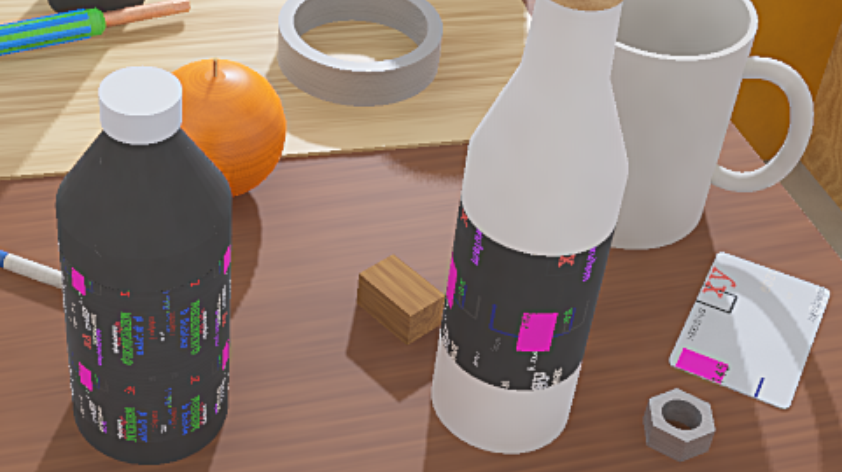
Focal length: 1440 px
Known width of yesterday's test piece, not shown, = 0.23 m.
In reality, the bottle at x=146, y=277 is 0.06 m wide.
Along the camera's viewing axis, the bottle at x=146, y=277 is 0.53 m out.
